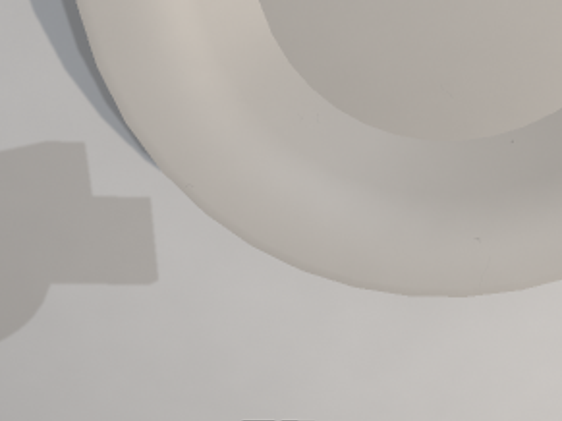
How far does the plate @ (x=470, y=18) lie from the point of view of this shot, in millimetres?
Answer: approx. 224 mm
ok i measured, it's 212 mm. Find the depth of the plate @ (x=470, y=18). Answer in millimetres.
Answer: 212 mm
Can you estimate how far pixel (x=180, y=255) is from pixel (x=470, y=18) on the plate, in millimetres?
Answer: approx. 102 mm
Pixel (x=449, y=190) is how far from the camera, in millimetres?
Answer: approx. 230 mm
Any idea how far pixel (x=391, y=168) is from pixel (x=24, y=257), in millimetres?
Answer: approx. 108 mm
